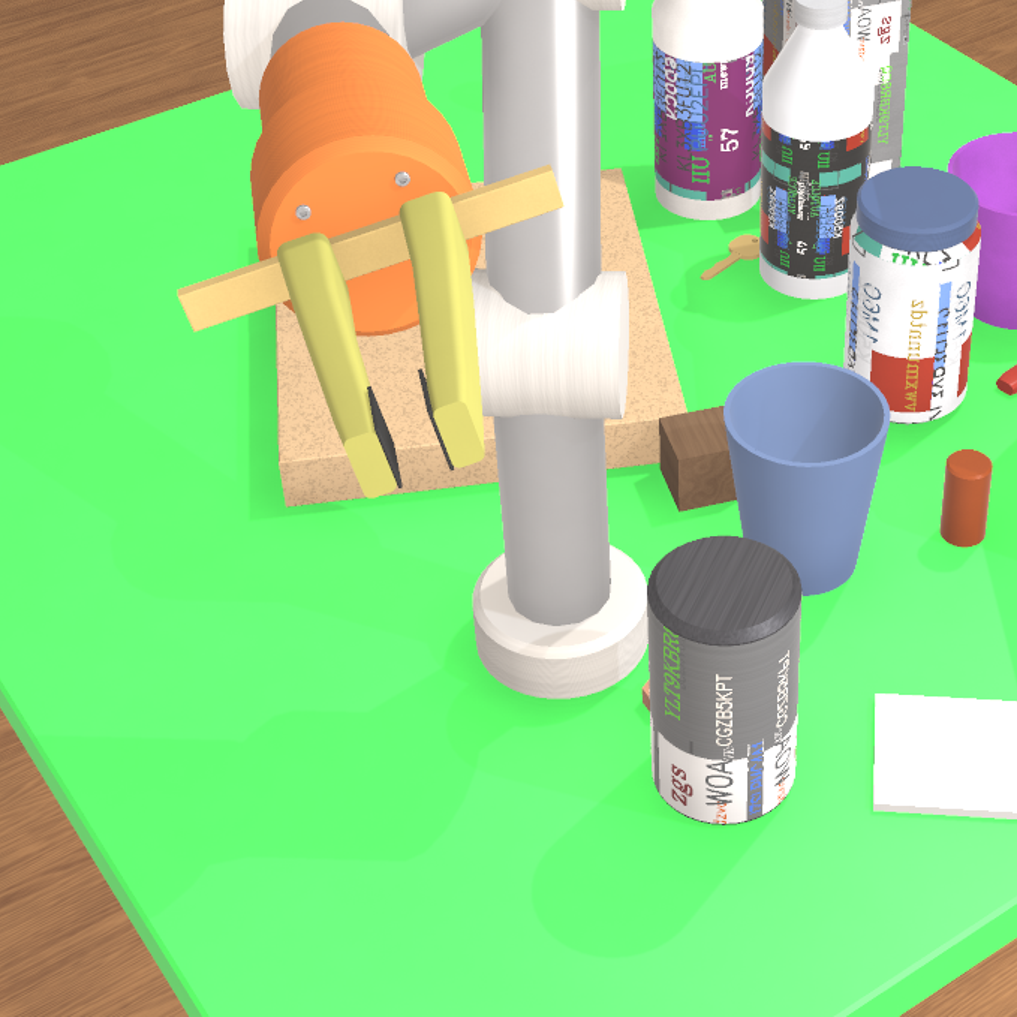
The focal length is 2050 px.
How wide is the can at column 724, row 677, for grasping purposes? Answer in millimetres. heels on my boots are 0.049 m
64
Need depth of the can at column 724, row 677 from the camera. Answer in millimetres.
859
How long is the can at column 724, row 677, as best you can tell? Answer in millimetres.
133
